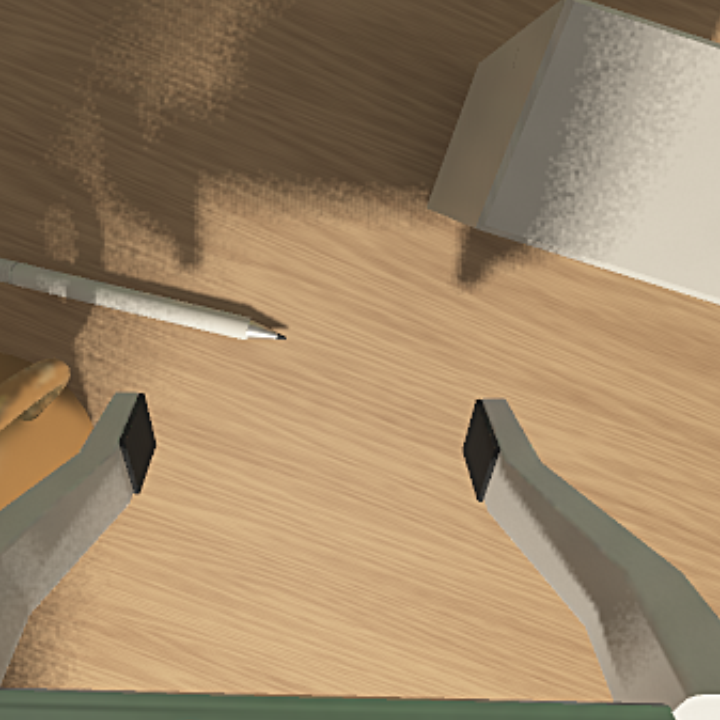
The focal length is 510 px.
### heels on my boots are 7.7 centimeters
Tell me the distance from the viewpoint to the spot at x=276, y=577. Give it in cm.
23.3 centimeters

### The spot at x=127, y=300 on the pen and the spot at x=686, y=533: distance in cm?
24.4 centimeters

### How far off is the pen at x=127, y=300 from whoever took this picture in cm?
17.6 centimeters

